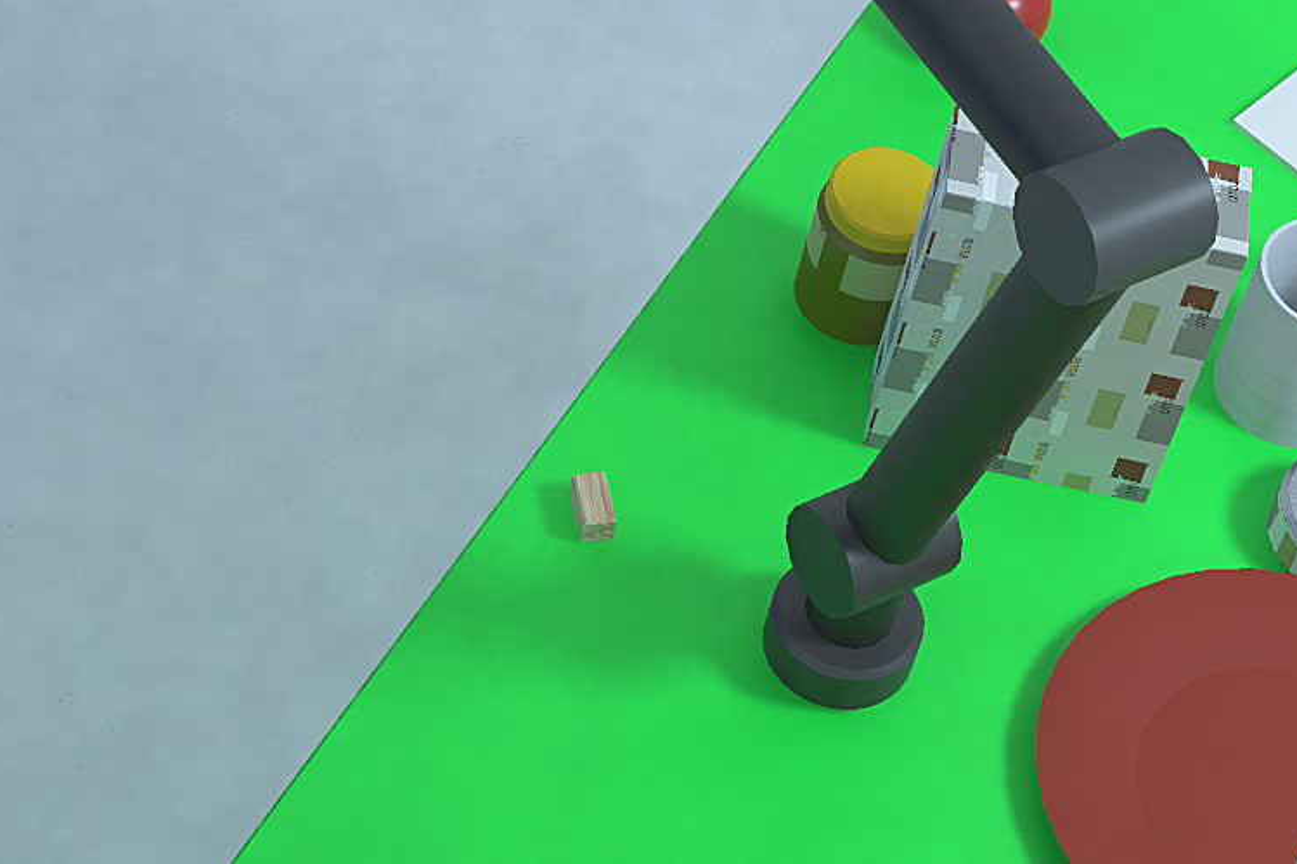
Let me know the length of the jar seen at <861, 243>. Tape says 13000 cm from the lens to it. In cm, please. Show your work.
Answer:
13000 cm can't be right, so I'll go by the picture.
Distance from the camera: about 222.4 cm
Opposite edges: (828, 335), (888, 147)
Size in pixels = sqrt((888 - 828)^2 + (335 - 147)^2) = 197 px
Focal length: about 4050 px
Real size = distance from the camera * size in pixels / focal length = 222.4 * 197 / 4050 = 10.8 cm
